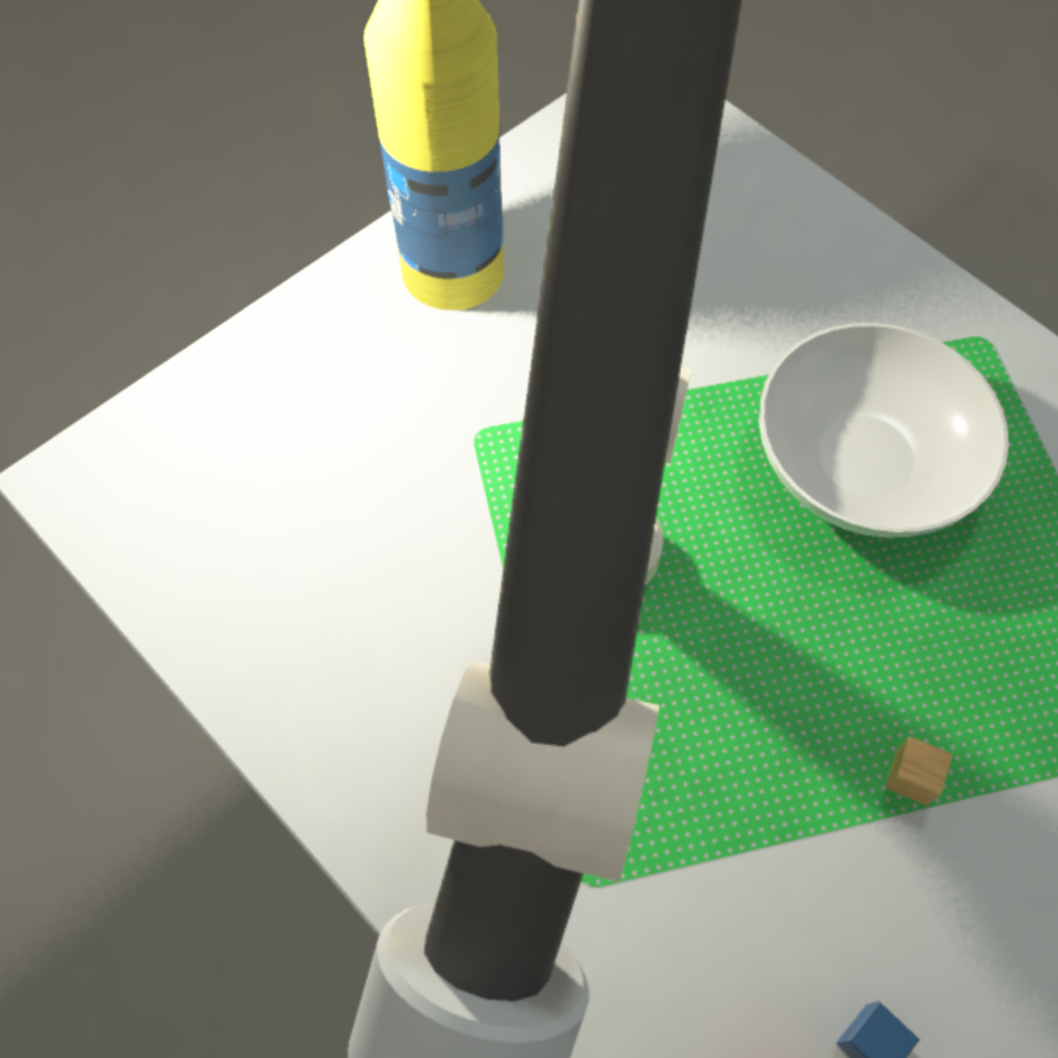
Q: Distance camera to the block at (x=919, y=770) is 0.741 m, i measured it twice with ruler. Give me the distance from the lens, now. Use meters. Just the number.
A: 0.741
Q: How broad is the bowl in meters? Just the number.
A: 0.183
